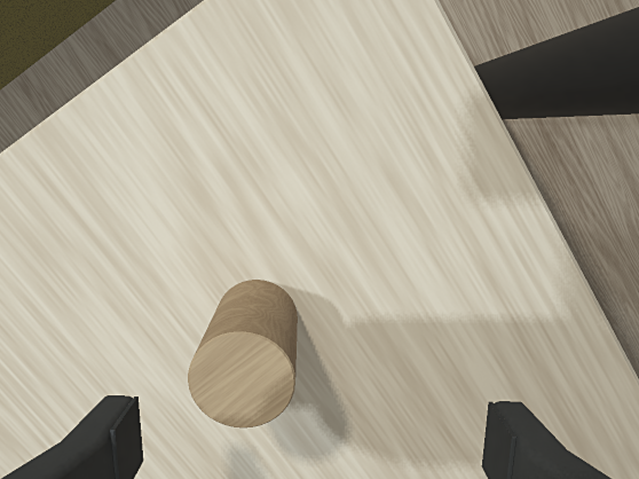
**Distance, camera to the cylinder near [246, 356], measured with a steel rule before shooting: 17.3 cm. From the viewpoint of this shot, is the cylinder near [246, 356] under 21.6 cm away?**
yes

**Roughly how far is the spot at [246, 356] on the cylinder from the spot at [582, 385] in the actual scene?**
18.9 cm

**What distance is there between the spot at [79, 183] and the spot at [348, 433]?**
19 cm

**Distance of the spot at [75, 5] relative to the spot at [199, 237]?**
91.9 cm

